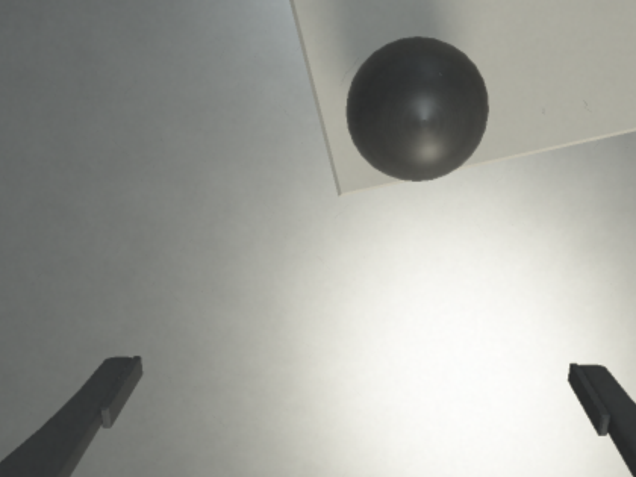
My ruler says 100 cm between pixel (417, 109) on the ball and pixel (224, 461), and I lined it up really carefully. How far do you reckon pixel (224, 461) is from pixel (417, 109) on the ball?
100 cm.
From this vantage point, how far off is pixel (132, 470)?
112.2 cm.
